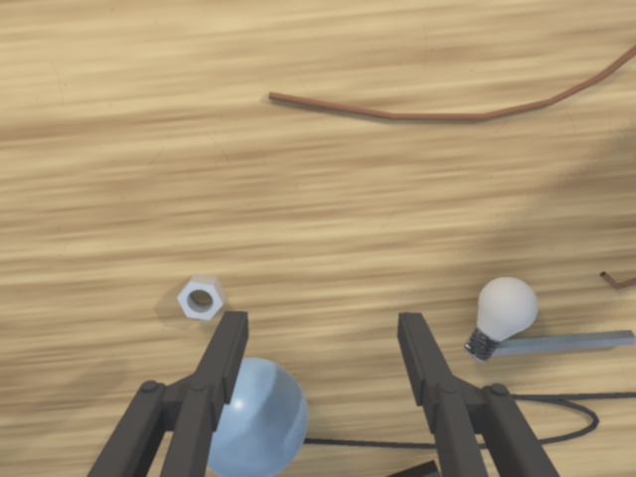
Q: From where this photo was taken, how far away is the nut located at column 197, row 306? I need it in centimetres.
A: 23.1 centimeters
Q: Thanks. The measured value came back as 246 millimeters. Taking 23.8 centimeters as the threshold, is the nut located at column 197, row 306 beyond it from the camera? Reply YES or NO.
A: YES
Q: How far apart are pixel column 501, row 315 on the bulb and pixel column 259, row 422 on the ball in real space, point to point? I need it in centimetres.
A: 12.8 centimeters
